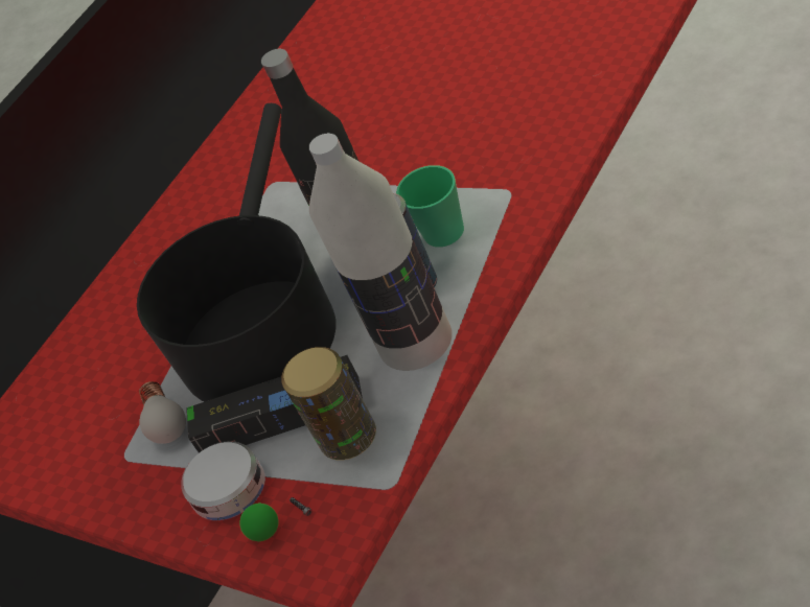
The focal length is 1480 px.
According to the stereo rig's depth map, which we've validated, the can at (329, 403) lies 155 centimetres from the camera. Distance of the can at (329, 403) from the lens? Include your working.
Depth = 155.0 cm (as stated)
Answer: 155.0 cm
